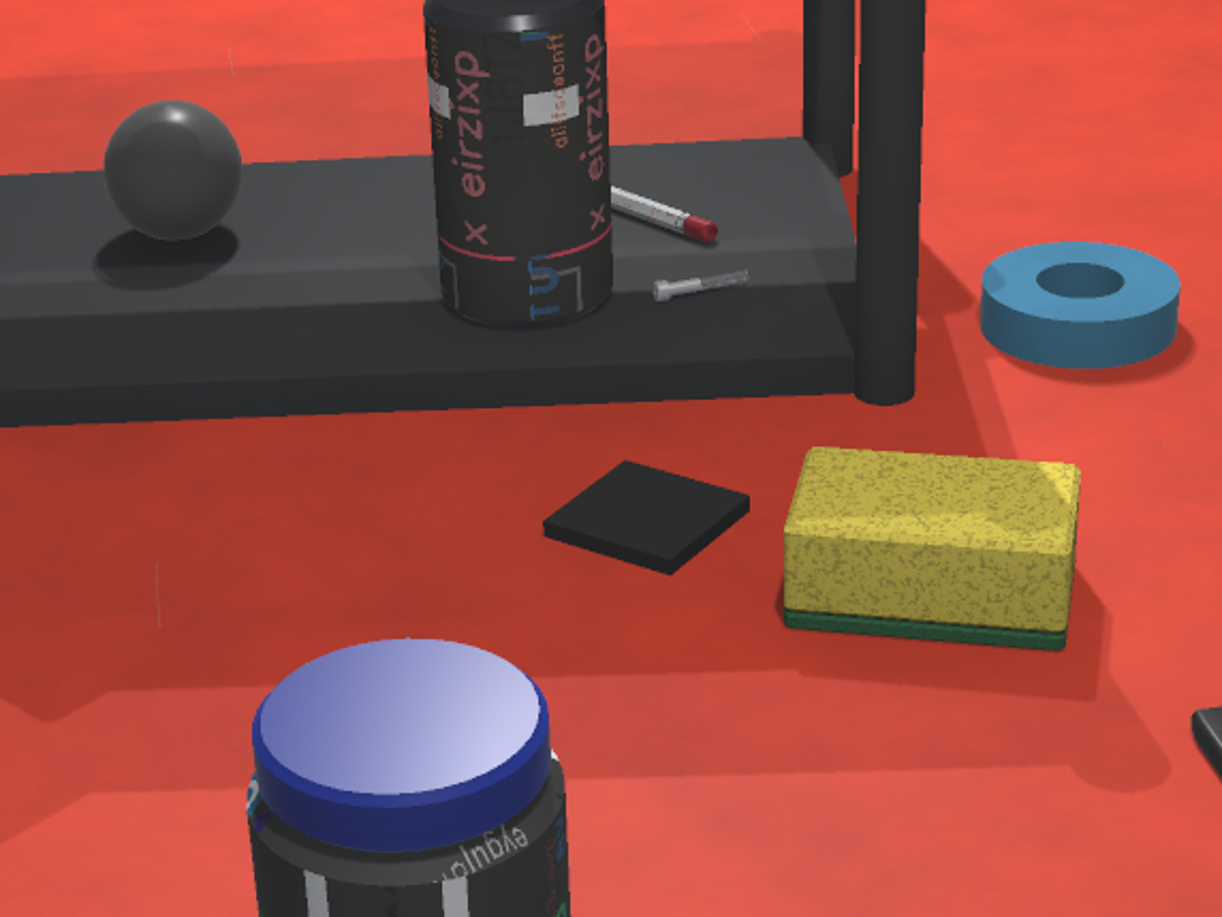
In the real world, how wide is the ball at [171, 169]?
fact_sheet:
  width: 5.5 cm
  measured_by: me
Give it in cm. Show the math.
Physical size = 5.5 cm (from the question)
No estimate is needed, so the answer is 5.5 cm.
